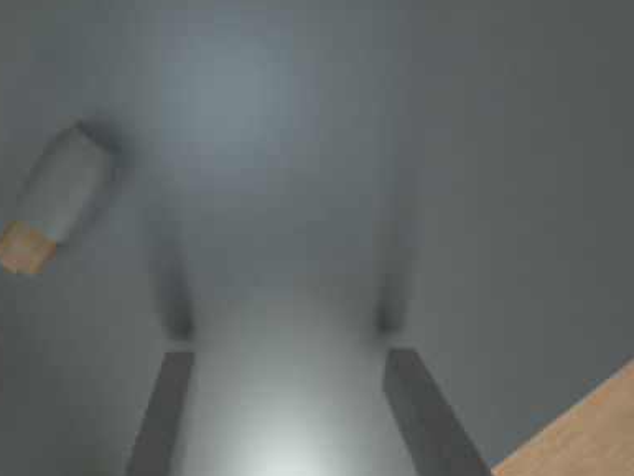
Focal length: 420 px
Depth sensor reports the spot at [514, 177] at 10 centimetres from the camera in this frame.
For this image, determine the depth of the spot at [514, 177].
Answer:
10 centimetres
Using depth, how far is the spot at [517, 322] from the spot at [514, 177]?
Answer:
3.9 centimetres
